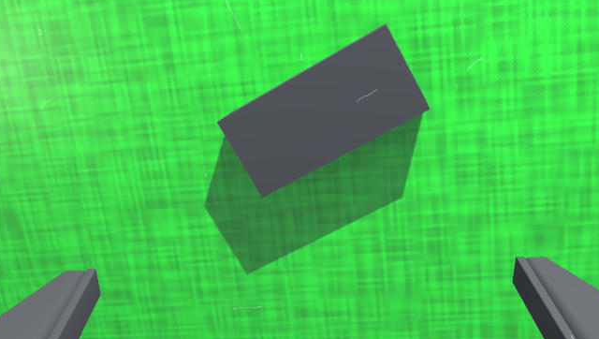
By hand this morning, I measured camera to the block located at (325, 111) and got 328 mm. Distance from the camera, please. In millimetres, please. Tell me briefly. The block located at (325, 111) sits 328 mm from the camera.
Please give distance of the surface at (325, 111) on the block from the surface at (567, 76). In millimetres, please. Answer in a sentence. In the real scene, the surface at (325, 111) on the block and the surface at (567, 76) are separated by 137 mm, point to point.
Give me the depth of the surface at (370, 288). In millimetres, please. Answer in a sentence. The surface at (370, 288) has a depth from the camera of 386 mm.
